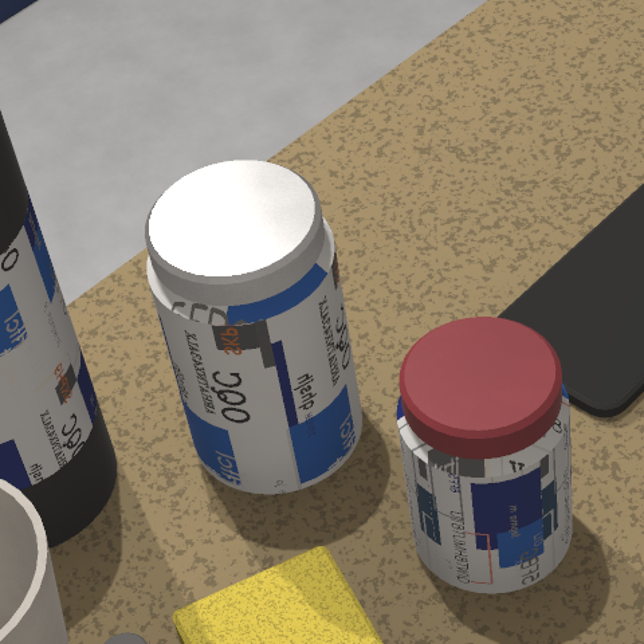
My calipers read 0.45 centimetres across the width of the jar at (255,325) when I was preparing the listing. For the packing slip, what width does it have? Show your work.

0.45 centimetres can't be right, so I'll go by the picture.
Distance ≈ 62.5 cm
Opposite edges: (168, 349), (344, 305)
Apparent size = √((344 - 168)² + (349 - 305)²) = 181 px
Focal length ≈ 1680 px
Actual size = distance × apparent size / focal length = 62.5 × 181 / 1680 = 6.7 cm
